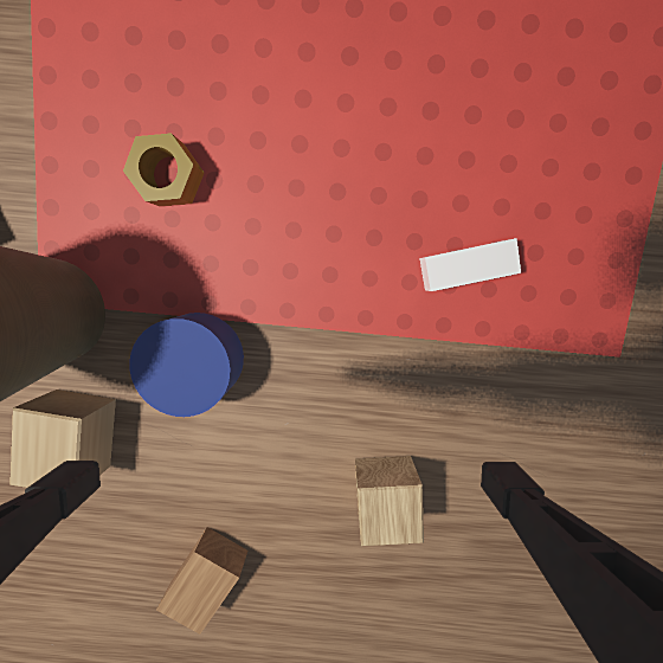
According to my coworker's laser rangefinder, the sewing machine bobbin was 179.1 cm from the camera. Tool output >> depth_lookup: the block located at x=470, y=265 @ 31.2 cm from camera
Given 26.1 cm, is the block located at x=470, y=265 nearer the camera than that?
no

